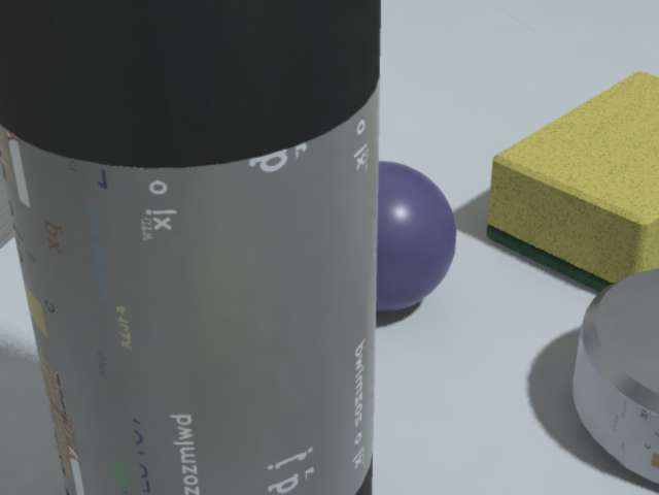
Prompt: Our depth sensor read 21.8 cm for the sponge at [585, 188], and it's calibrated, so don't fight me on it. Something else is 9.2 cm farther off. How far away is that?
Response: That comes to 31 cm.

